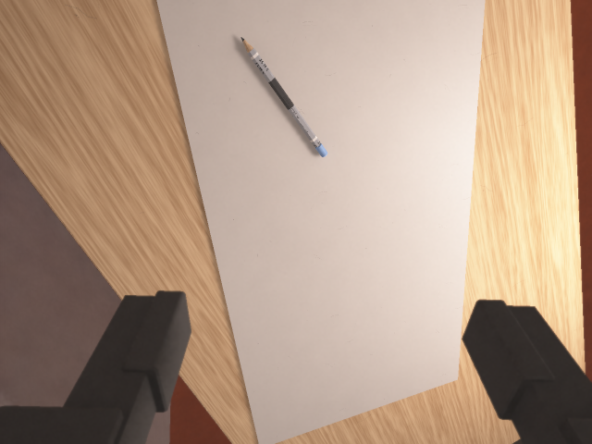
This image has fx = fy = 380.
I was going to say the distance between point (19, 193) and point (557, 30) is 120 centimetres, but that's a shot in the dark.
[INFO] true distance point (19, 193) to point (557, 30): 100.4 centimetres.
